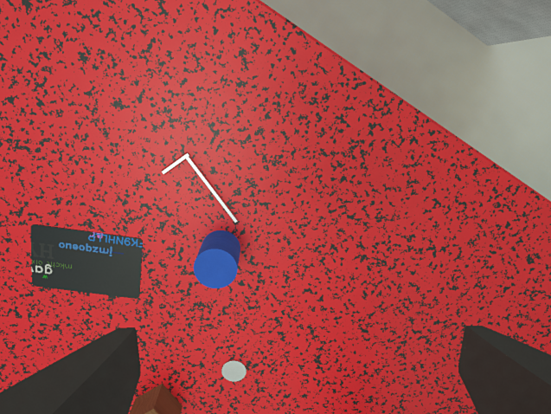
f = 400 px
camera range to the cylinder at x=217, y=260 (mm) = 284
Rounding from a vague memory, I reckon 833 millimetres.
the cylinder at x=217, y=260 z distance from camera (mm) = 284
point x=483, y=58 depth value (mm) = 1072
